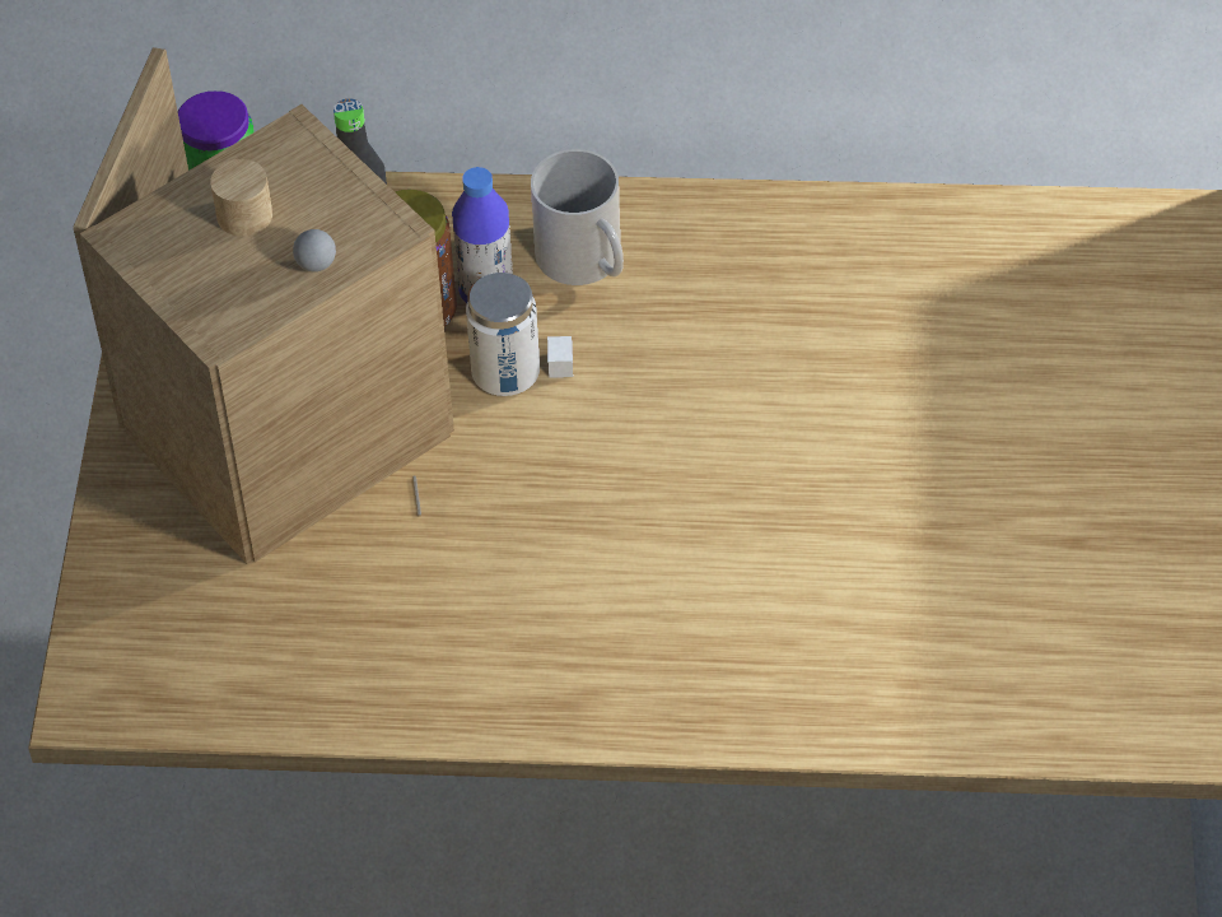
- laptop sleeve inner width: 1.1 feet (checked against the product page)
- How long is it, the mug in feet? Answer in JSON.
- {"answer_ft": 0.5}
